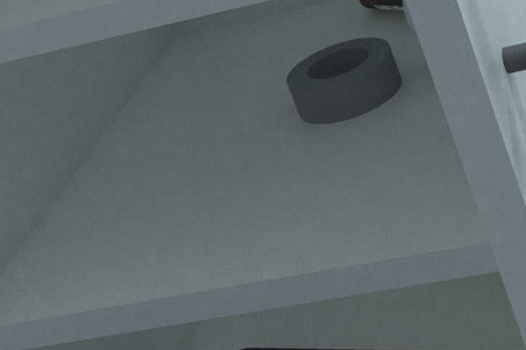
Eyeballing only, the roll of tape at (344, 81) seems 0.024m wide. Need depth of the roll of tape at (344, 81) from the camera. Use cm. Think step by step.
True size ≈ 5.2 cm
Edges: (294, 100), (395, 62)
Size in the image = √((395 - 294)² + (100 - 62)²) = 108 px
Focal length ≈ 1810 px
Distance = focal length · true size / size in the image = 1810 · 5.2 / 108 = 87.1 cm
